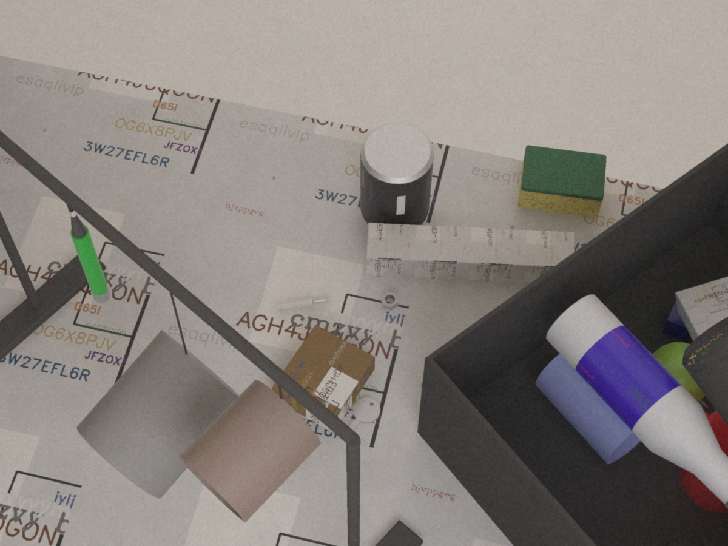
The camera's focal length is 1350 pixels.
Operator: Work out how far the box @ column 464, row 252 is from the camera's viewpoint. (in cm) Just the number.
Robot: 137.6
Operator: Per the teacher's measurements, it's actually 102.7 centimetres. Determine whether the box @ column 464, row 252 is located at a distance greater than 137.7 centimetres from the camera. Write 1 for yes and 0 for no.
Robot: 0
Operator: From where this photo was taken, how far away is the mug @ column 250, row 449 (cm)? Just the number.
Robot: 71
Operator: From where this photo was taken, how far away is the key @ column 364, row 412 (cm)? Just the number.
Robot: 99.1
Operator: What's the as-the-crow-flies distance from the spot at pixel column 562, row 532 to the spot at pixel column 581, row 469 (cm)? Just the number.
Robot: 13.4
